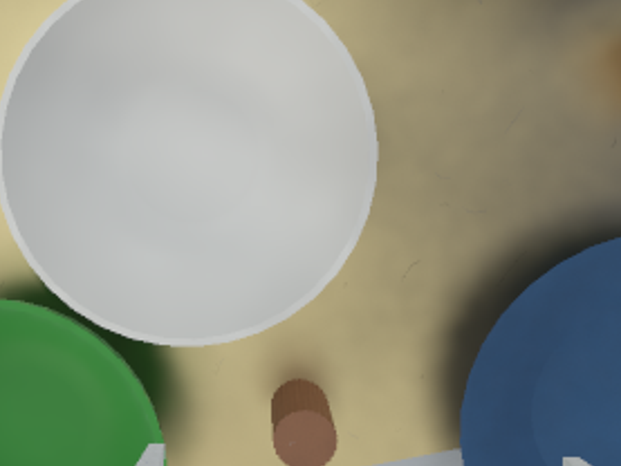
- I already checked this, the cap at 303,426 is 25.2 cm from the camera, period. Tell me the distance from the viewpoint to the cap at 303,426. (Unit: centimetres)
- That's 25.2 cm.
